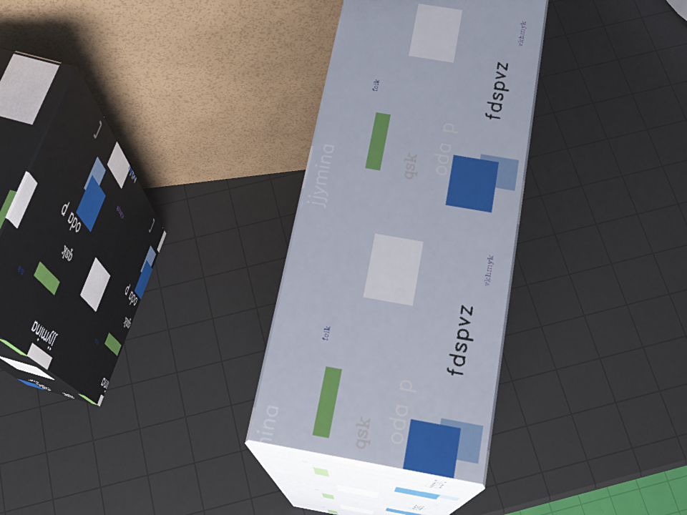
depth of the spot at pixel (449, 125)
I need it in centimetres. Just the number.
27.3
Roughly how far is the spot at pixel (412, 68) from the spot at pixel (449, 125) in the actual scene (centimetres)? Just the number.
2.3
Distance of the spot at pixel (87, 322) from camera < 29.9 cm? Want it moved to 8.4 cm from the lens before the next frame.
no
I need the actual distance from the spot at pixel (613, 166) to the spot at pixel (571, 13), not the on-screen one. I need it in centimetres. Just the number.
10.1
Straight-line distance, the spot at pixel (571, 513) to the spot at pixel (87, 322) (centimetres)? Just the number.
110.5
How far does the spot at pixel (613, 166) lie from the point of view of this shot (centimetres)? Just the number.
49.8
